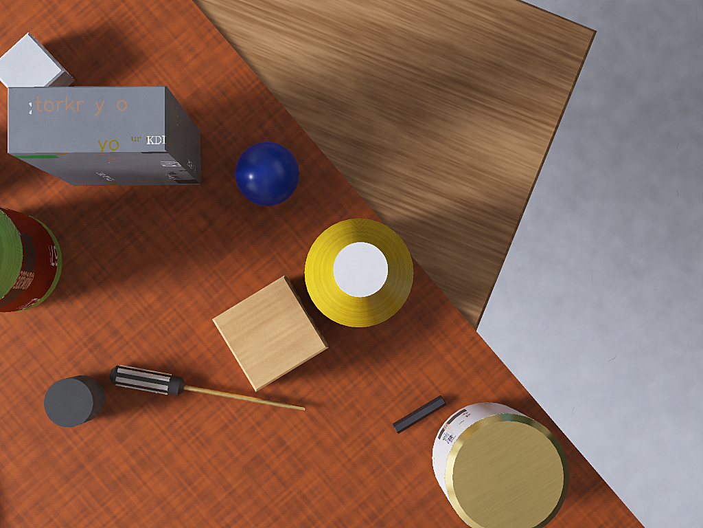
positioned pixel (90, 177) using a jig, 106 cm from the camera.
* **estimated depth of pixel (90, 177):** 106 cm.
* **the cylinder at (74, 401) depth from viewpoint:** 107 cm.
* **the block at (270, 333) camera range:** 106 cm.
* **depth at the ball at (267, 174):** 108 cm.
